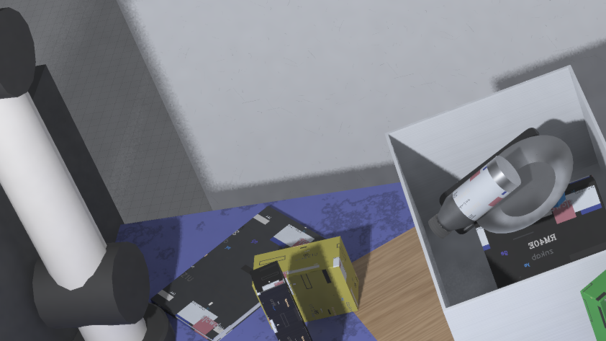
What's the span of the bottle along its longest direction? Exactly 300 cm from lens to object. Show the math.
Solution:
Distance: about 300.0 cm, as given
Edge pixels: (433, 231), (512, 166)
Size in pixels = sqrt((512 - 433)^2 + (231 - 166)^2) = 102 px
Focal length: about 2370 px
True size = distance * size in pixels / focal length = 300.0 * 102 / 2370 = 12.9 cm
